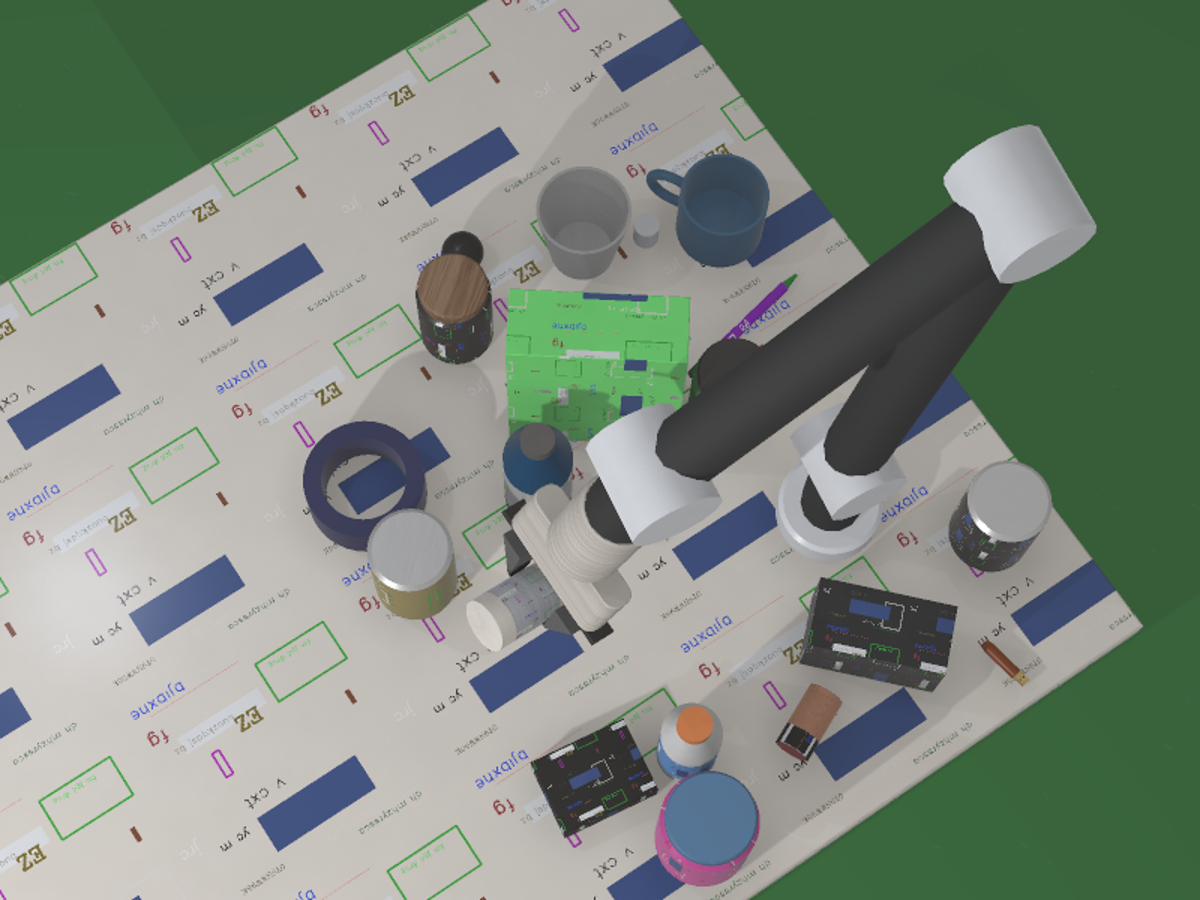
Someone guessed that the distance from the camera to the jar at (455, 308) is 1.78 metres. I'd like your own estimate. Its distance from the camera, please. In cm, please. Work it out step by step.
Physical size: about 6.6 cm
Edges: (418, 311), (491, 306)
Size in pixels = sqrt((491 - 418)^2 + (311 - 306)^2) = 73 px
Focal length: about 2340 px
Distance = focal length * physical size / size in pixels = 2340 * 6.6 / 73 = 211.6 cm
